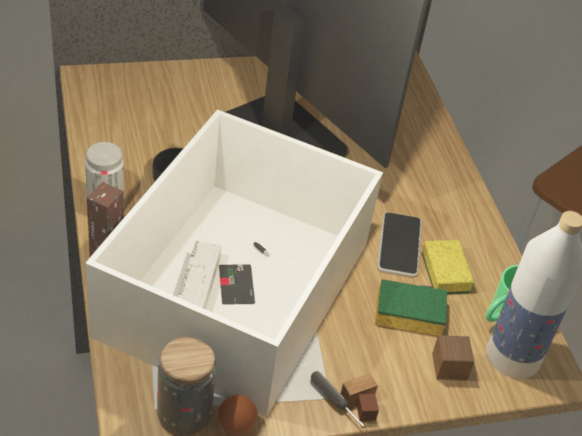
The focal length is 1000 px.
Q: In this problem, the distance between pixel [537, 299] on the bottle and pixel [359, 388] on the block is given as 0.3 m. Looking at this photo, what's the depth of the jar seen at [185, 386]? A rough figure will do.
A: 1.4 m
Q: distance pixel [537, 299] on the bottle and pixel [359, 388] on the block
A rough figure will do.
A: 0.3 m
